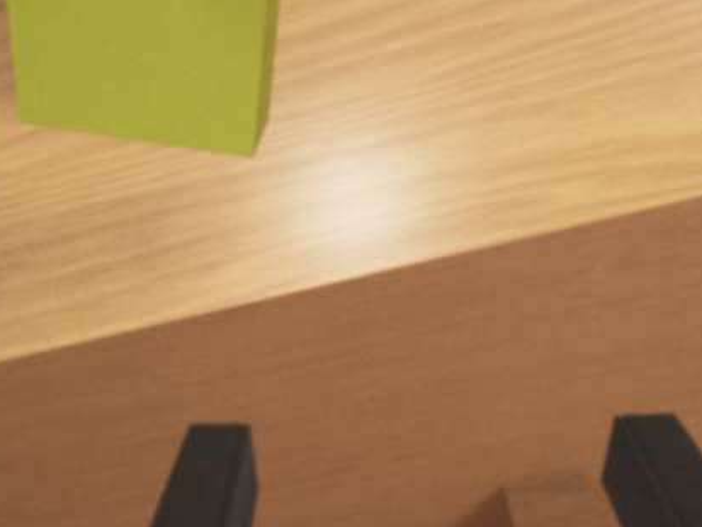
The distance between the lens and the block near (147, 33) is 16.9cm.
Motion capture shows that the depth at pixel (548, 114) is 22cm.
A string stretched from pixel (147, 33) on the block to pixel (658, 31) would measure 15.8cm.
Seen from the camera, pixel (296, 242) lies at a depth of 24.7cm.
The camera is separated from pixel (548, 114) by 22cm.
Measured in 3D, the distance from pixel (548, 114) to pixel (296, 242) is 10.2cm.
